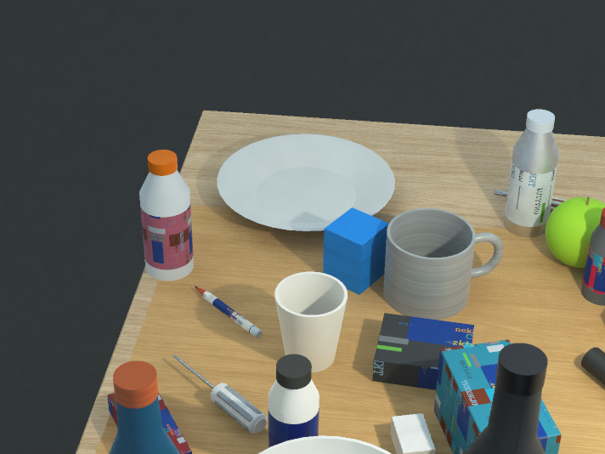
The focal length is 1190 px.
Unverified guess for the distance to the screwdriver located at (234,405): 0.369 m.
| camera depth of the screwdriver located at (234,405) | 1.095 m |
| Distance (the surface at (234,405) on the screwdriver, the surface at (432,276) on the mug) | 0.247 m |
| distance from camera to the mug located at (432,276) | 1.196 m |
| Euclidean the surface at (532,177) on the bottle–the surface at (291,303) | 0.323 m |
